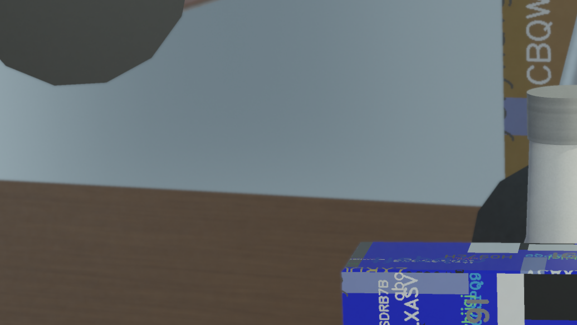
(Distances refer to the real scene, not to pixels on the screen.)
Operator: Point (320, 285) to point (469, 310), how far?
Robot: 413.1 cm
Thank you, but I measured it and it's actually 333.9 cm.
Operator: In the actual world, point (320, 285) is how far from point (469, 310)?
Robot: 333.9 cm
